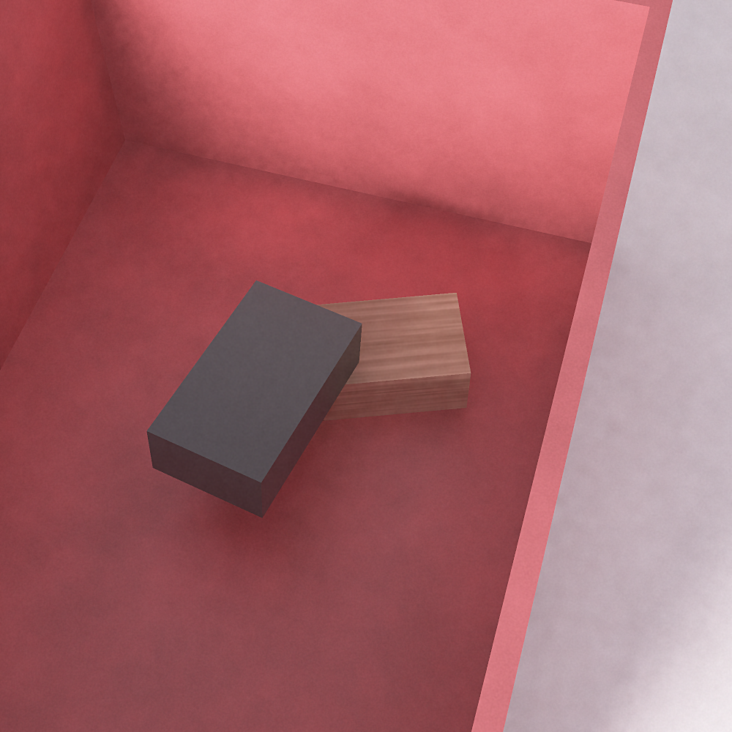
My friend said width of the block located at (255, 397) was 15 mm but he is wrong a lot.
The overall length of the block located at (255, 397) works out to 103 mm.
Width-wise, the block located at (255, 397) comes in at 63 mm.
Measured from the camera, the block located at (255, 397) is 543 mm away.
